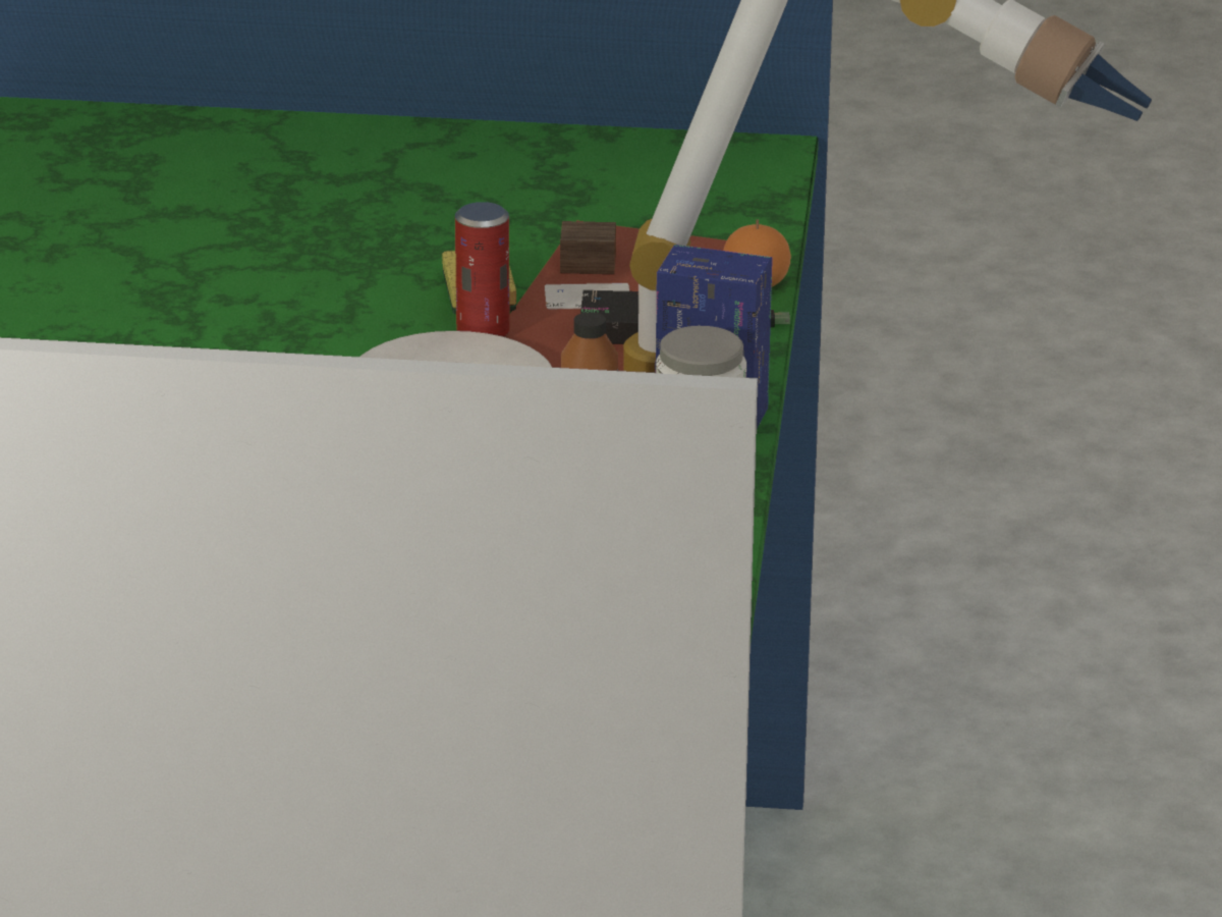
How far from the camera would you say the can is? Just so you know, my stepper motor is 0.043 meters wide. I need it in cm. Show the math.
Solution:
Actual size ≈ 5.2 cm
Endpoints: (455, 269), (508, 269)
Apparent size = 508 − 455 = 53 px
Focal length ≈ 3870 px
Depth = focal length × actual size / apparent size = 3870 × 5.2 / 53 = 379.7 cm
